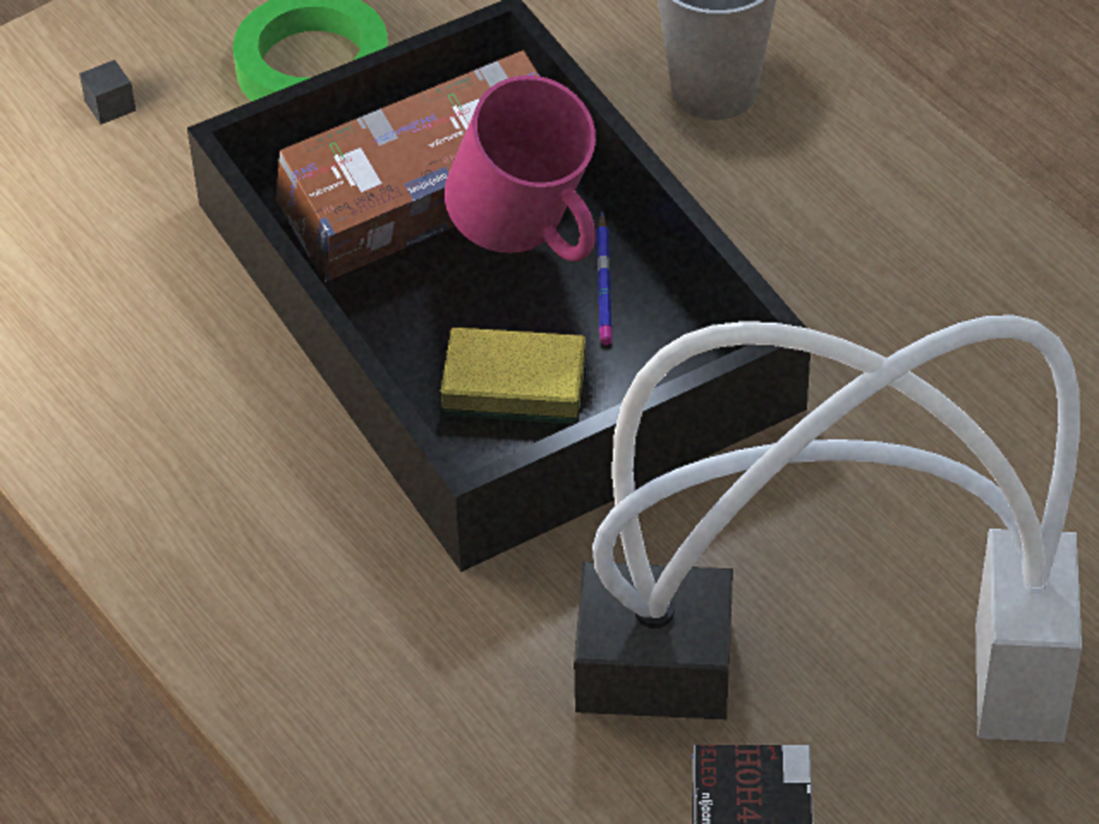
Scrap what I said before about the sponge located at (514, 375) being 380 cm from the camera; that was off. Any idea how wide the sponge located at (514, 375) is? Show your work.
Depth ≈ 197.2 cm
Opposite edges: (510, 420), (516, 332)
Apparent size = √((516 - 510)² + (420 - 332)²) = 88 px
Focal length ≈ 3000 px
Physical size = depth × apparent size / focal length = 197.2 × 88 / 3000 = 5.8 cm
